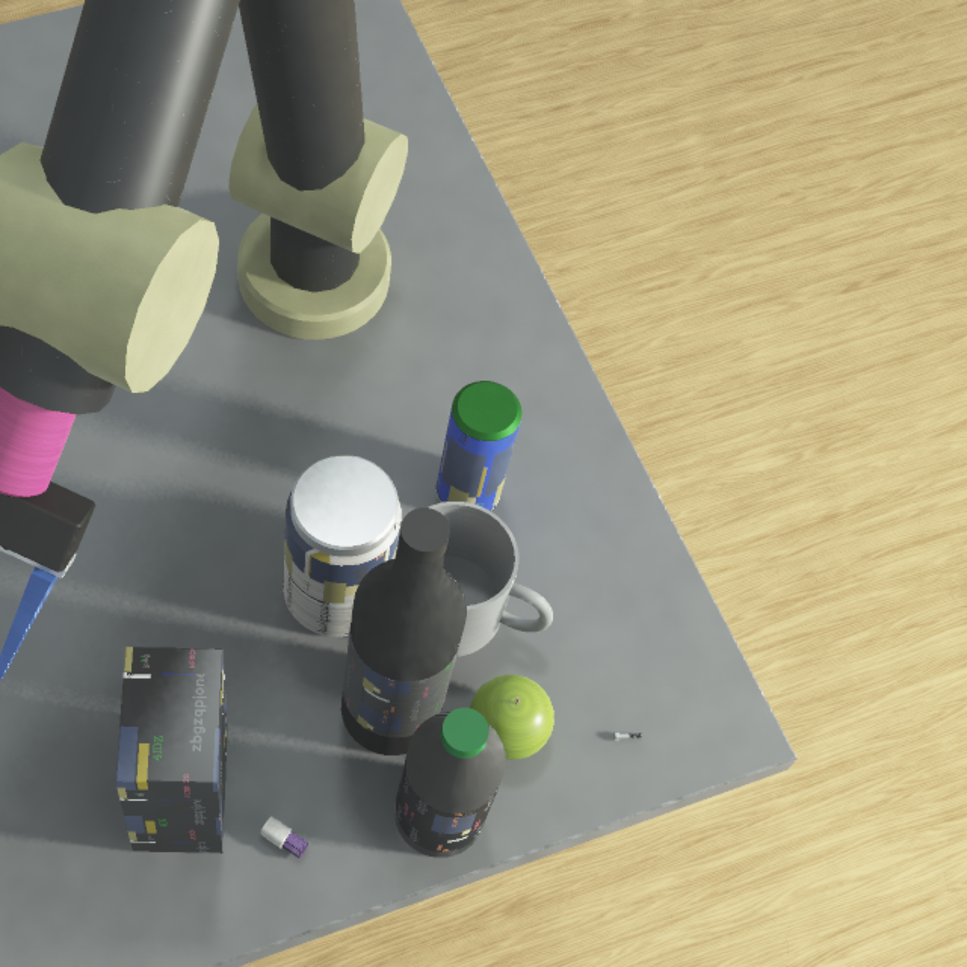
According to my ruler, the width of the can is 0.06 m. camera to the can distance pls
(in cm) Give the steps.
Physical span: about 6.0 cm, as given
Edges: (446, 438), (512, 451)
Apparent span = sqrt((512 - 446)^2 + (451 - 438)^2) = 67 px
Focal length: about 1620 px
Distance = focal length * physical span / apparent span = 1620 * 6.0 / 67 = 145.1 cm
